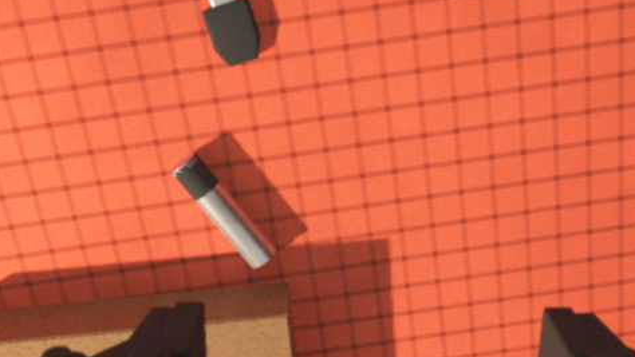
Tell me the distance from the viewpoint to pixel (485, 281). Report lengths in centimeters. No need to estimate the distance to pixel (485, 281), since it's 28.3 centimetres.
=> 28.3
